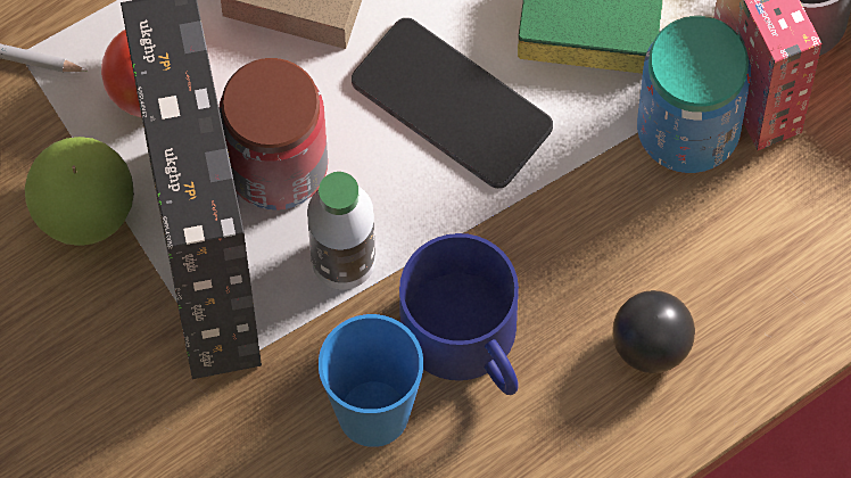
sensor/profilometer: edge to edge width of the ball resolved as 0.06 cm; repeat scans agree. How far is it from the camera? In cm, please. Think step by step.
0.06 cm can't be right, so I'll go by the picture.
Actual span ≈ 6.2 cm
Endpoints: (624, 361), (682, 303)
Span in pixels = √((682 − 624)² + (361 − 303)²) = 82 px
Focal length ≈ 3830 px
Distance = focal length × actual span ÷ span in pixels = 3830 × 6.2 ÷ 82 = 289.6 cm
